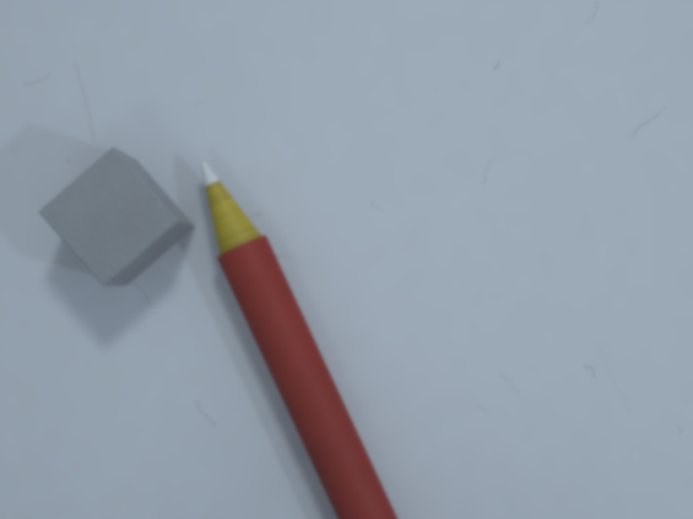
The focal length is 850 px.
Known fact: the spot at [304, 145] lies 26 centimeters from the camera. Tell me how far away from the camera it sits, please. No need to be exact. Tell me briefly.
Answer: The depth is 26 centimeters.
